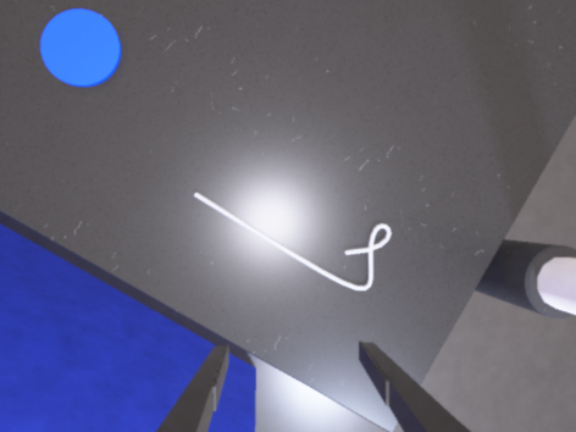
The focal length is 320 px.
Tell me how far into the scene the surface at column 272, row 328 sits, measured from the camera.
Roughly 0.39 metres
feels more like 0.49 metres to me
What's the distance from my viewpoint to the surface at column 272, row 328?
Roughly 0.39 metres
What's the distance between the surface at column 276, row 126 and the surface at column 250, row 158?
Roughly 0.05 metres
